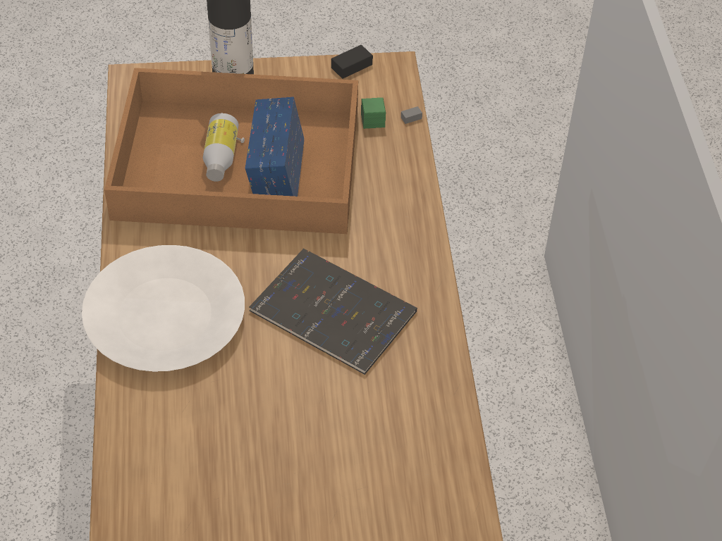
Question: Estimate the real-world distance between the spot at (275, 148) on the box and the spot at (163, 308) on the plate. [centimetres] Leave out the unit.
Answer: 33

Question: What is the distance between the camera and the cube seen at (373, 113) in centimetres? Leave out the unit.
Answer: 240

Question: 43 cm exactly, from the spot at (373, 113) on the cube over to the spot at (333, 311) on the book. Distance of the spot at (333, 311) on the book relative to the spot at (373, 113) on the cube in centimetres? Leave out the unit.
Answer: 43

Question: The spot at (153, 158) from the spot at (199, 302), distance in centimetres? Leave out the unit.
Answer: 34

